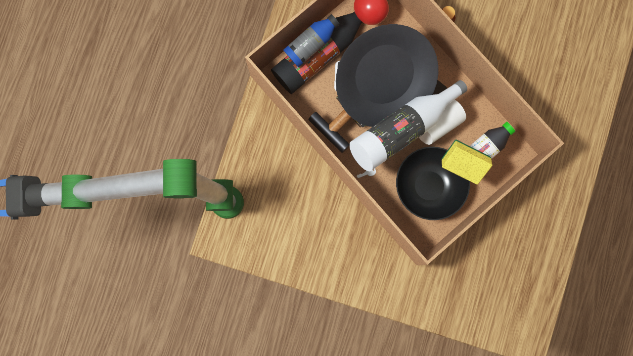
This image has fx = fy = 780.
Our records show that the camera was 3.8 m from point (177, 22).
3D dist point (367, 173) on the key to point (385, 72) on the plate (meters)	0.4
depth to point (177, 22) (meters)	3.8
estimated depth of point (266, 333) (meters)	3.6
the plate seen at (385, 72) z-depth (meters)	2.4
